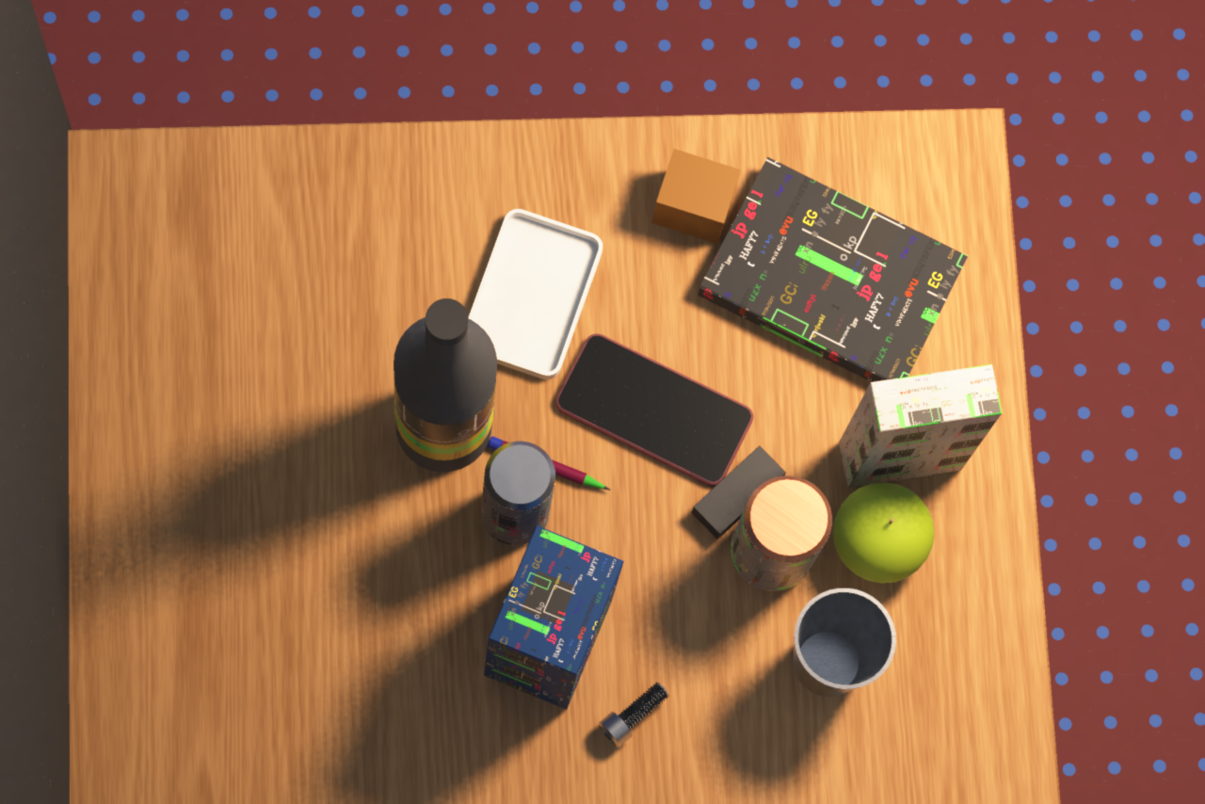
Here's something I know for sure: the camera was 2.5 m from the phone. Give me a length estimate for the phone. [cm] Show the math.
Depth = 250.0 cm, as given
Edge pixels: (571, 368), (737, 450)
Size in the image = sqrt((737 - 571)^2 + (450 - 368)^2) = 185 px
Focal length: about 3150 px
Physical size = depth * size in the image / focal length = 250.0 * 185 / 3150 = 14.7 cm
